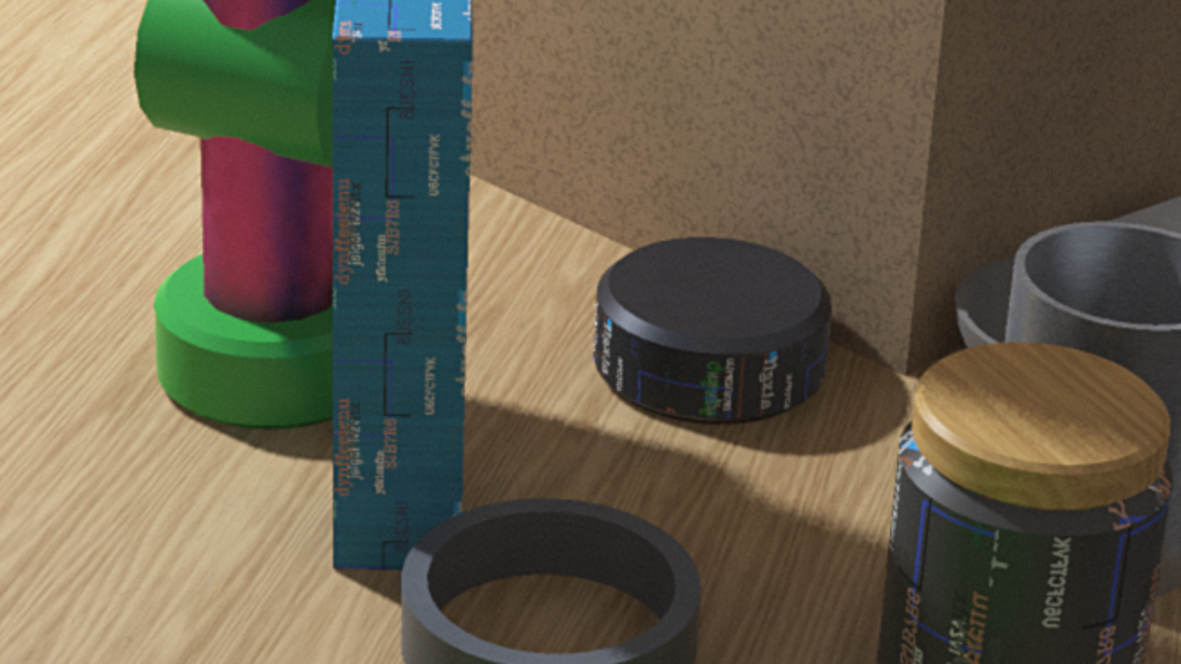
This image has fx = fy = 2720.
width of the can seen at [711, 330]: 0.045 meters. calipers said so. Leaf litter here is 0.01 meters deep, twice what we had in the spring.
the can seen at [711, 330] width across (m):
0.045
